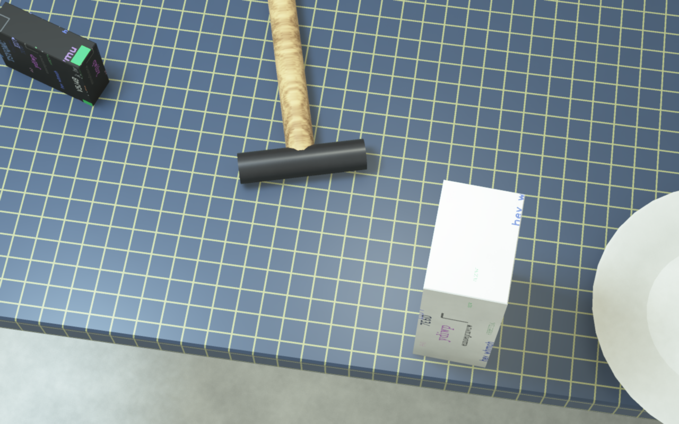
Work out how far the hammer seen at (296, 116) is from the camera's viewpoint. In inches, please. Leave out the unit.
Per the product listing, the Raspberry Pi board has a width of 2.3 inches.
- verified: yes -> 44.1
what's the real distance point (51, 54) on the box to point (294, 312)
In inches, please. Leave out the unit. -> 11.8
